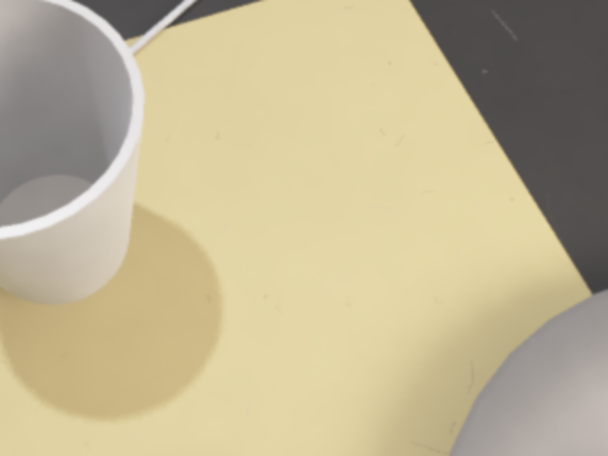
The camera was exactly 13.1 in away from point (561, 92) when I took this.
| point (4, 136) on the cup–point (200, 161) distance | 3.2 in. |
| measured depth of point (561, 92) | 13.1 in. |
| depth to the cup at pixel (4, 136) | 9.6 in. |
